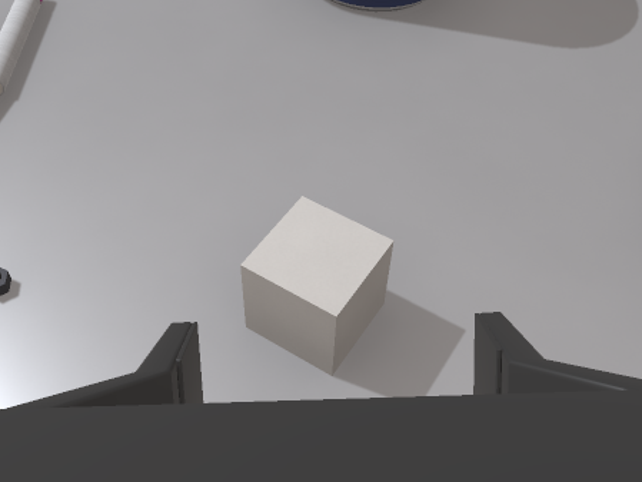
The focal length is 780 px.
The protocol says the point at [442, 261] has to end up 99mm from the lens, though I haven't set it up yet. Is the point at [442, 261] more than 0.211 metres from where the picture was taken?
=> Yes.
